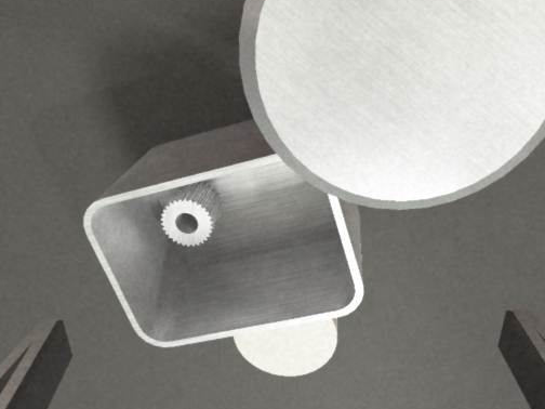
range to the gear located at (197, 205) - 22.5 centimeters
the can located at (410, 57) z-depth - 9.5 centimeters
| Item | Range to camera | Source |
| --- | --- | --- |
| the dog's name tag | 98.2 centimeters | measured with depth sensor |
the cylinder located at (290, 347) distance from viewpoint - 25.5 centimeters
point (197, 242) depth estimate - 23.4 centimeters
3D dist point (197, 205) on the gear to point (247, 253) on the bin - 4.6 centimeters
